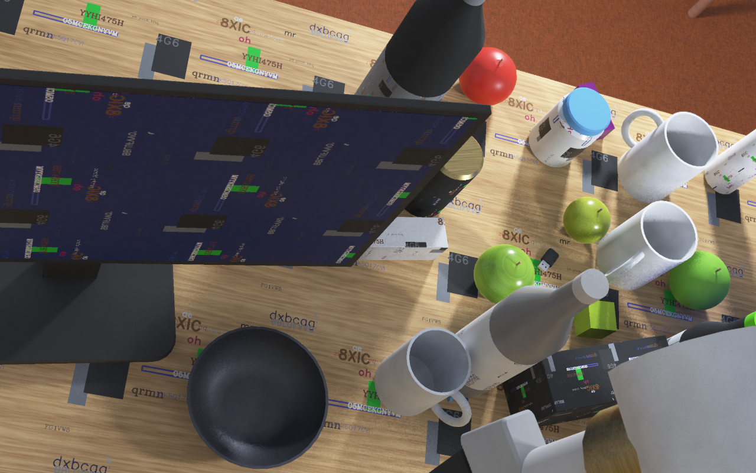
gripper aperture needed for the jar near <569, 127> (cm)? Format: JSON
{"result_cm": 6.6}

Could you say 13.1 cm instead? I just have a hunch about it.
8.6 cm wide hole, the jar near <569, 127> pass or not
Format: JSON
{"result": true}

